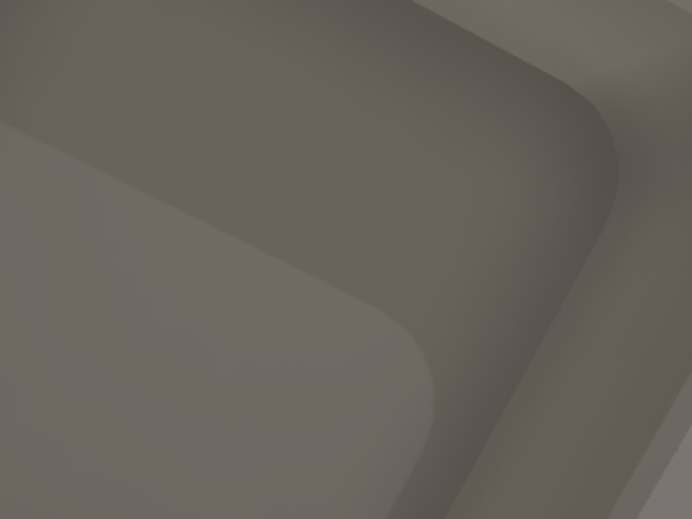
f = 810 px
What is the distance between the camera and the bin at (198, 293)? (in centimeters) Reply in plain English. Somewhere near 27.3 centimetres.
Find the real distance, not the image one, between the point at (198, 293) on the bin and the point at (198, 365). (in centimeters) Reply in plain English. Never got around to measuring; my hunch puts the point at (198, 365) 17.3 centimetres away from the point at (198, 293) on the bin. Approximately 2.5 centimetres.
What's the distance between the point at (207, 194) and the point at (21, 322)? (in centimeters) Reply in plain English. My estimate is 7.8 centimetres.
